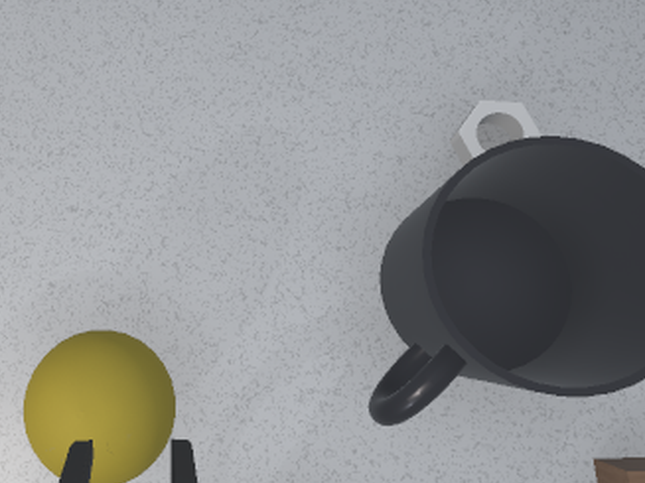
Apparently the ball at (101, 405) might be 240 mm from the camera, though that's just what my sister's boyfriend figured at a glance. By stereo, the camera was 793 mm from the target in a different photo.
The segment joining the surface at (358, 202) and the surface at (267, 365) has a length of 91 mm.
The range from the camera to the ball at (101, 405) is 267 mm.
